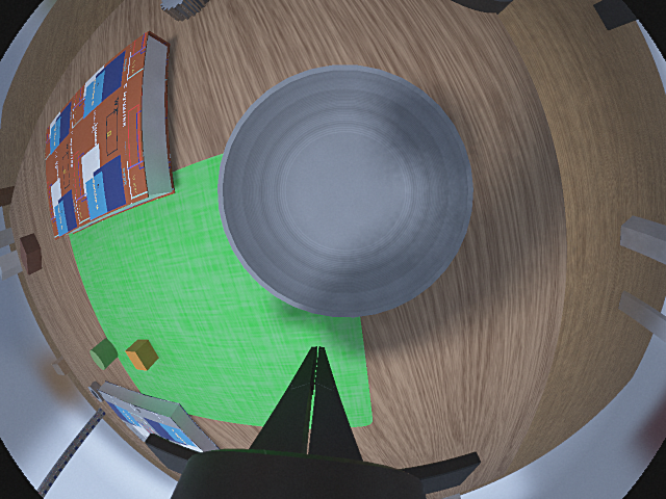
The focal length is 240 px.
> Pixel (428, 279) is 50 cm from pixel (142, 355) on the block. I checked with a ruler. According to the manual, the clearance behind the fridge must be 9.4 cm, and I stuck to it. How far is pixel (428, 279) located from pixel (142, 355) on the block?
50 cm
